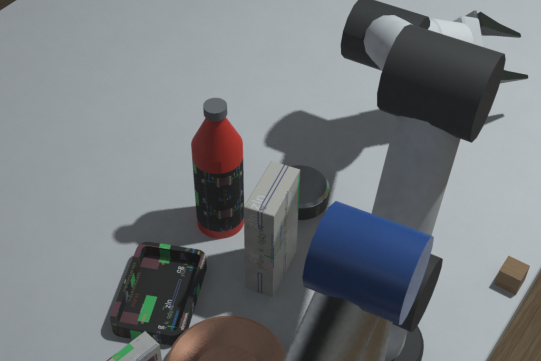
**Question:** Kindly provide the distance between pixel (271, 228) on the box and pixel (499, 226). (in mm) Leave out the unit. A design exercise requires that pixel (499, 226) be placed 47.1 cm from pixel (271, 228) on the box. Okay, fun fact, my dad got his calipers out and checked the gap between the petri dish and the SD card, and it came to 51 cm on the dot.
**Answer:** 378

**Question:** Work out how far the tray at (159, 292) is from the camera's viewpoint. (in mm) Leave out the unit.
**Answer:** 1136

